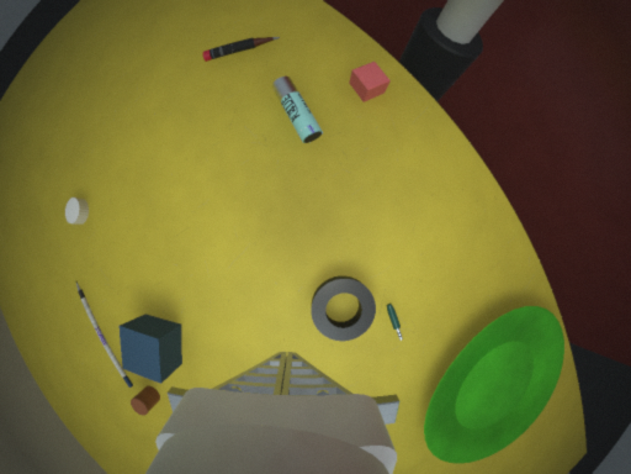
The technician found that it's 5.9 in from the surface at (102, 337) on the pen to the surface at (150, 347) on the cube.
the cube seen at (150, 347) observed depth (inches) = 9.4
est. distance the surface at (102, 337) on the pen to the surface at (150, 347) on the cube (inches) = 5.9
